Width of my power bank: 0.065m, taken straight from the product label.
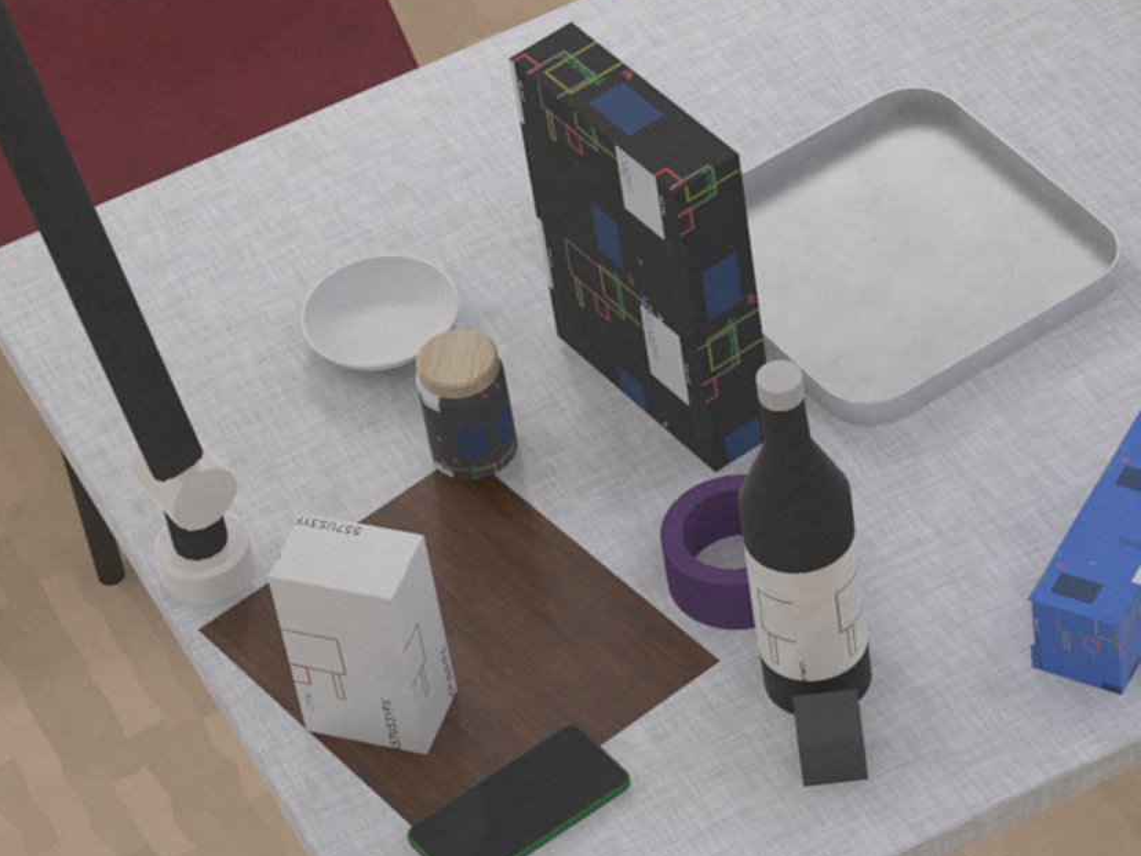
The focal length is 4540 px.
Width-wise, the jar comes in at 0.06m.
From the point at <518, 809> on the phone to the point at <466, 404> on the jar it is 0.33m.
